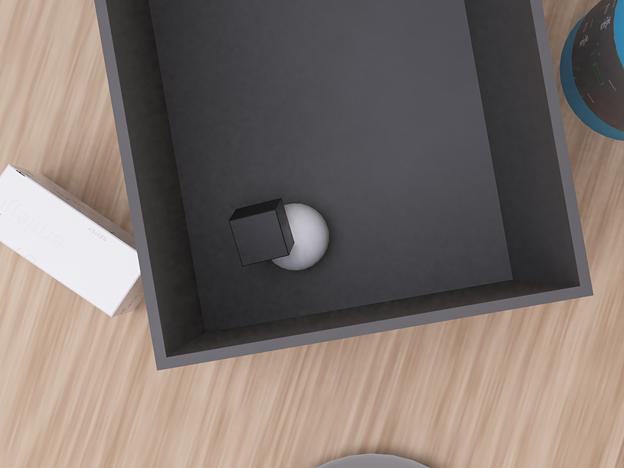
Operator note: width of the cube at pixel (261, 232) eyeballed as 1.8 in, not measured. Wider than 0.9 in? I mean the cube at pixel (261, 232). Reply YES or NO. YES
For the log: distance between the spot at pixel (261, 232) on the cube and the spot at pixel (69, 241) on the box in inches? roughly 4.2 in
